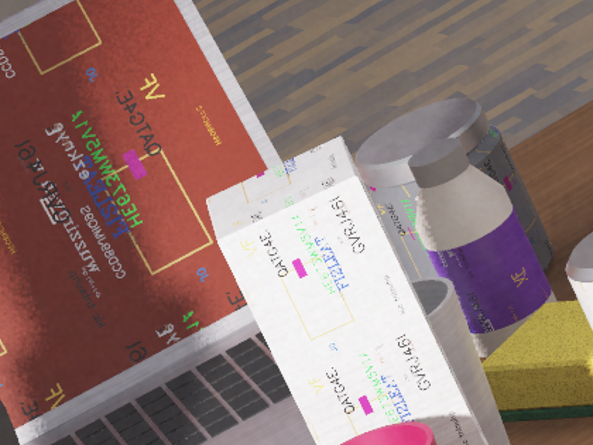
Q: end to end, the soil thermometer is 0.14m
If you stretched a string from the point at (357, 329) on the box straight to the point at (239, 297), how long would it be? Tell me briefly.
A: Somewhere around 0.48m.
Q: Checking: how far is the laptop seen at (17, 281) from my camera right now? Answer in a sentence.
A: Its depth is about 2.72m.
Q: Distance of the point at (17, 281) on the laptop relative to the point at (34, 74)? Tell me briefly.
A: Looks like 0.12m.
